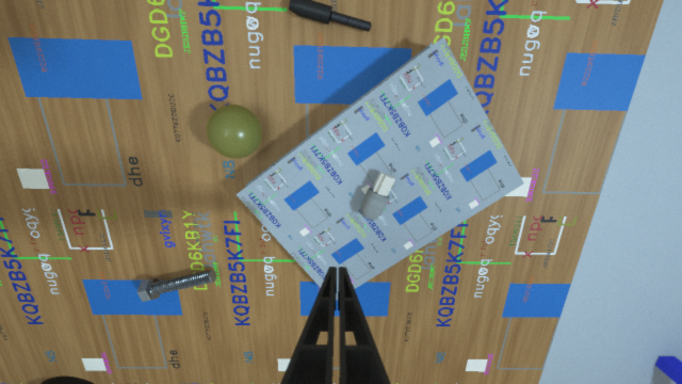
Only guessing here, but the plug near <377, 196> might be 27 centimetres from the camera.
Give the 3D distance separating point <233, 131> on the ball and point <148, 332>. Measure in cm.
24.8 centimeters

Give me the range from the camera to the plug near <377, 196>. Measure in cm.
21.9 centimeters

